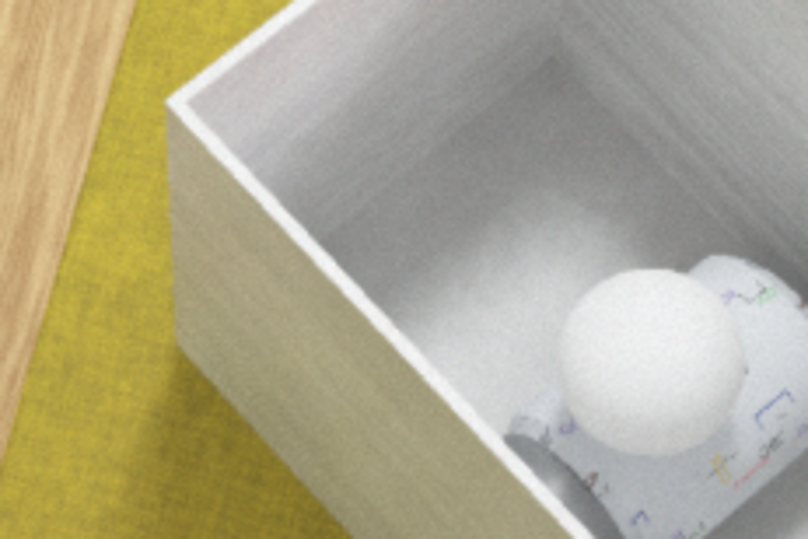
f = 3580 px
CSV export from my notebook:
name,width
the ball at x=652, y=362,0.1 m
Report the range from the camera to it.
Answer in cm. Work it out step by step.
Actual size = 10.0 cm (as stated)
Opposite edges: (557, 362), (743, 362)
Size in the image = 743 - 557 = 186 px
Distance = focal length * actual size / size in the image = 3580 * 10.0 / 186 = 192.5 cm
